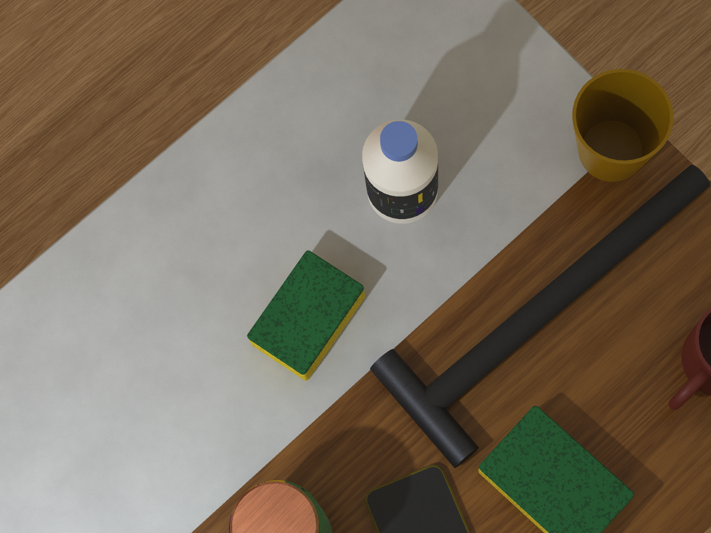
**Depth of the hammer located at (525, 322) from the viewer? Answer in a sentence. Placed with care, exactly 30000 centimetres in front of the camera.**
That 30000 centimetres doesn't fit this picture. I'd estimate 136 centimetres.

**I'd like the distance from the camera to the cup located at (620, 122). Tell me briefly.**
Roughly 142 centimetres.

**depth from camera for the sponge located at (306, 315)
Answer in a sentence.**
Its depth is about 136 centimetres.

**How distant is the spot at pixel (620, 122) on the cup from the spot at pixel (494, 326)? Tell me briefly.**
Roughly 21 centimetres in a straight line.

